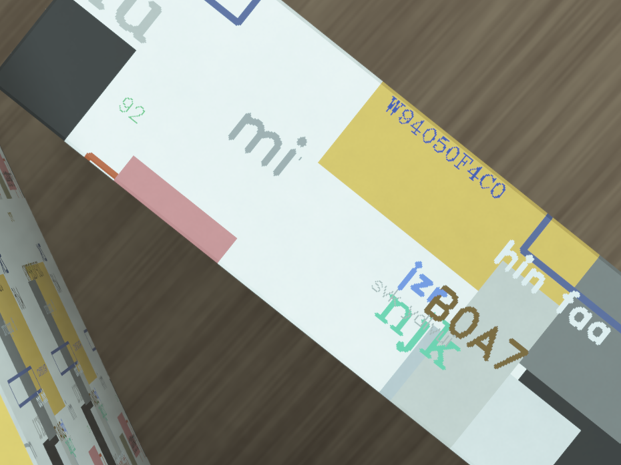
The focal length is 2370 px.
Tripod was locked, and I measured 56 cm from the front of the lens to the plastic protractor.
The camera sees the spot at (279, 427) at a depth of 73.7 cm.
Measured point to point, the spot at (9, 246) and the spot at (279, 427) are 12.6 cm apart.
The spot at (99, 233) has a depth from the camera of 73.5 cm.
